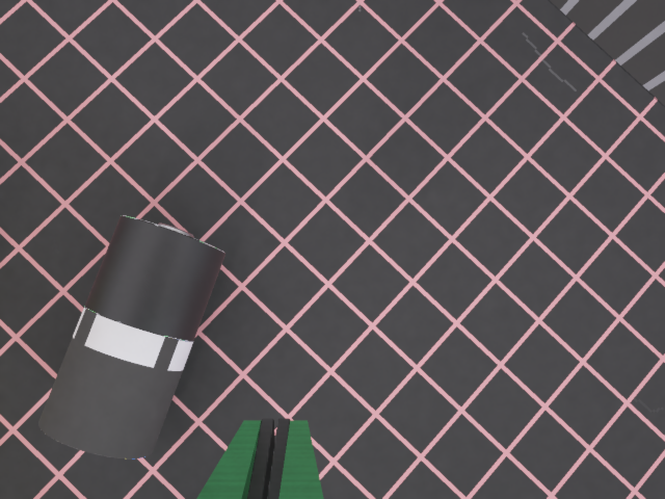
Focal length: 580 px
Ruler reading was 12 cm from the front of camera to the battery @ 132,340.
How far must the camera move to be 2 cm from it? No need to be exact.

Going by the figure you gave, it's 10 cm.

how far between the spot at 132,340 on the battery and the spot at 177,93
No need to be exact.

7 cm

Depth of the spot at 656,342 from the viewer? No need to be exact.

15 cm.

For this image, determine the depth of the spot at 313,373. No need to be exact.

15 cm from the camera.

